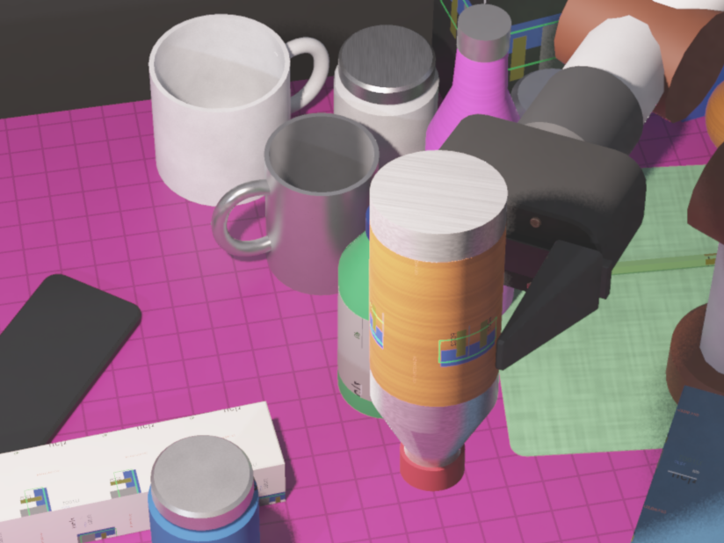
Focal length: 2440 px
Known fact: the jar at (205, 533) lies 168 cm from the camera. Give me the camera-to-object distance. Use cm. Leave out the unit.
168
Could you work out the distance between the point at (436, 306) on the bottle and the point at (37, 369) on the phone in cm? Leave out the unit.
67
